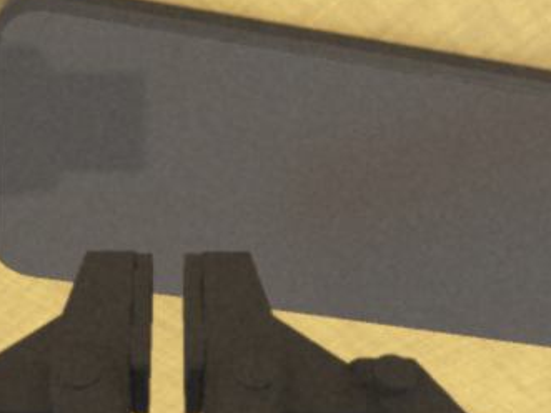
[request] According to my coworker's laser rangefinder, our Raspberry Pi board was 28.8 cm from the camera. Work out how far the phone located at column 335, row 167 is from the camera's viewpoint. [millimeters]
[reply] Looks like 157mm.
